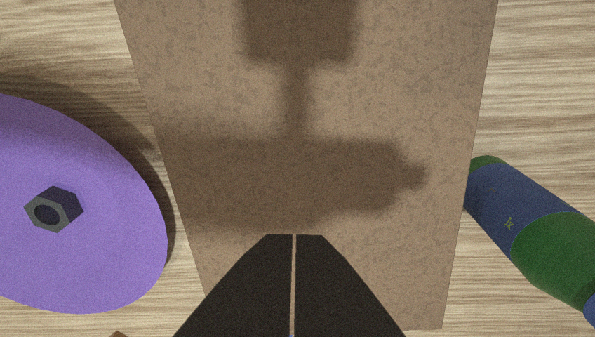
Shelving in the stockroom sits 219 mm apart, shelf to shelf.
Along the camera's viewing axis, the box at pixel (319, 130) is 137 mm out.
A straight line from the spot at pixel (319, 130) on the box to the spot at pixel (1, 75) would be 245 mm long.
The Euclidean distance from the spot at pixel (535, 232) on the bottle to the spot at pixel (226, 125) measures 172 mm.
